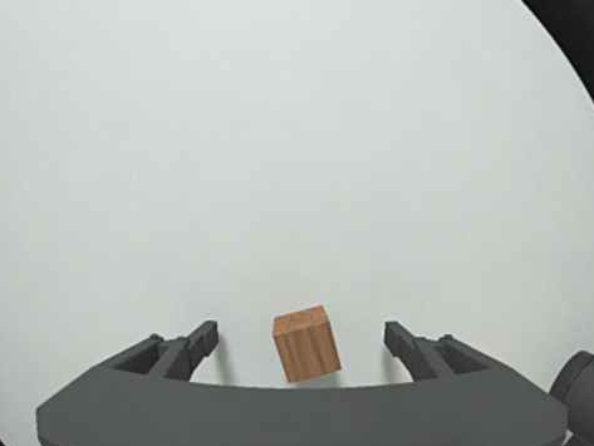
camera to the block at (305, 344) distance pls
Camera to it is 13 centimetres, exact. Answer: 13 centimetres
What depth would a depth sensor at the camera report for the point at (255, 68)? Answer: 16 centimetres
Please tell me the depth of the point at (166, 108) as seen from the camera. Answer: 16 centimetres
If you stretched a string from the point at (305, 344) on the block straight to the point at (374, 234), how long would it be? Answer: 7 centimetres
